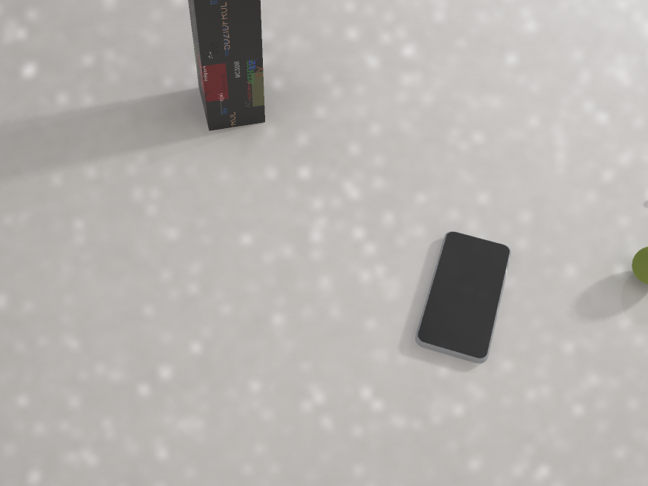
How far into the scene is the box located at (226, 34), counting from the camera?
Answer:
~822mm
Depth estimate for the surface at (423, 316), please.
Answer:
~761mm
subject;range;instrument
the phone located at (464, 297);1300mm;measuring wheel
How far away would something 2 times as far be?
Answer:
2600mm
